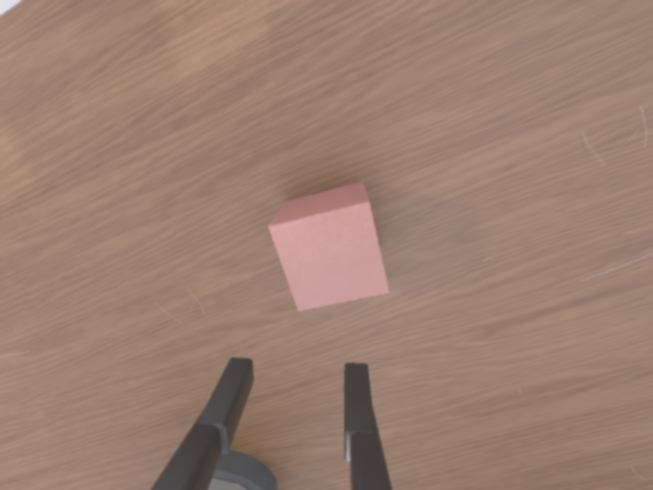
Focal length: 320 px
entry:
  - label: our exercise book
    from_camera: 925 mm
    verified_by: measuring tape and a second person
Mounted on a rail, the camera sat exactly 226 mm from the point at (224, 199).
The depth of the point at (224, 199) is 226 mm.
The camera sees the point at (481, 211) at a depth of 220 mm.
